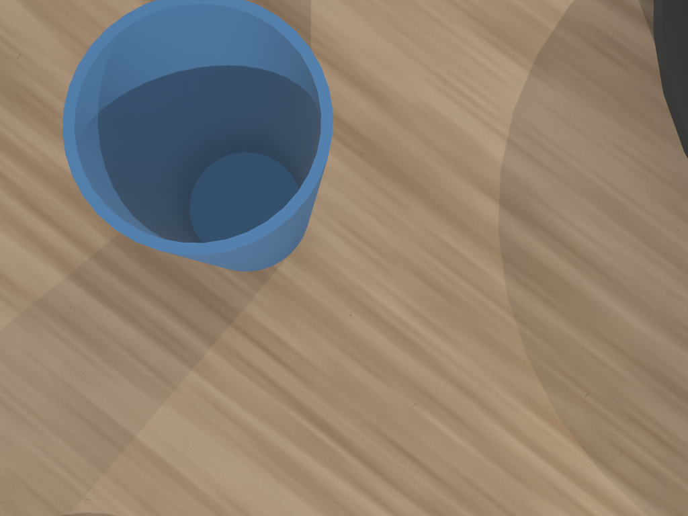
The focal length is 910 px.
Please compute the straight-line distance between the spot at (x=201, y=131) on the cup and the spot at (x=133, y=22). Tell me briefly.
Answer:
About 8.1 centimeters.
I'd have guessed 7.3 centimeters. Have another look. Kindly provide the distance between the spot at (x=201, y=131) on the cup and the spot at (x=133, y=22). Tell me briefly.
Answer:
Straight line: 8.1 centimeters.
